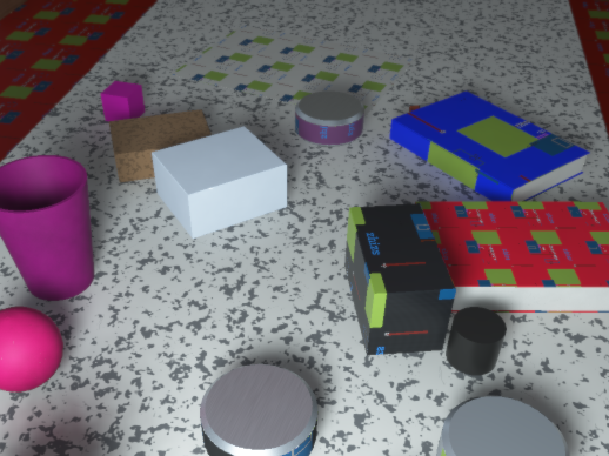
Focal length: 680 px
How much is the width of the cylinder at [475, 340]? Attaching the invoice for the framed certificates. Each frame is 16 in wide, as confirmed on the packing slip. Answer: 1.5 in
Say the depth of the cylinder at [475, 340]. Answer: 20.9 in
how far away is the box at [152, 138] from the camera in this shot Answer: 30.3 in
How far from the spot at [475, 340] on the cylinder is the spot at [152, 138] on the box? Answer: 17.1 in
